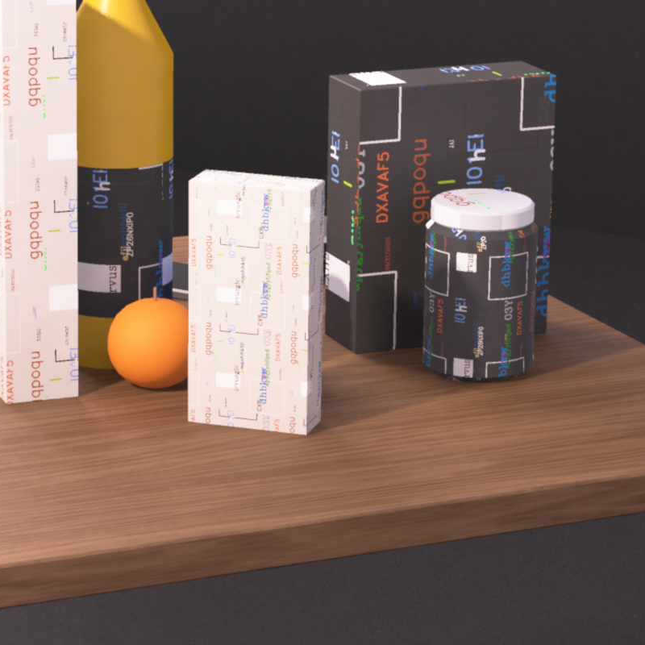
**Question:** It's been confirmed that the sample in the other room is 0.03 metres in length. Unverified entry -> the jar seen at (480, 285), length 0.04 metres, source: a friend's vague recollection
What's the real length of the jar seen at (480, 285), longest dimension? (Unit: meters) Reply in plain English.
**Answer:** My estimate is 0.15 metres.

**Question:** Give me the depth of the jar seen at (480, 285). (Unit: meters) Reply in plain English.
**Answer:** Estimated at 2.28 metres.

